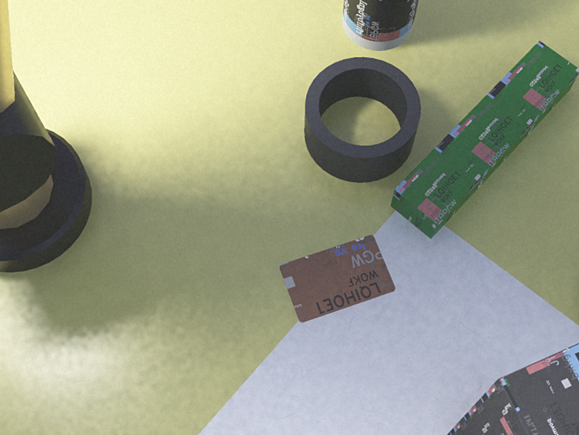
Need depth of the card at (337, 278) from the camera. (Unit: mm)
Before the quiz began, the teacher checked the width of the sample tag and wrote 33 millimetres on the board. 759
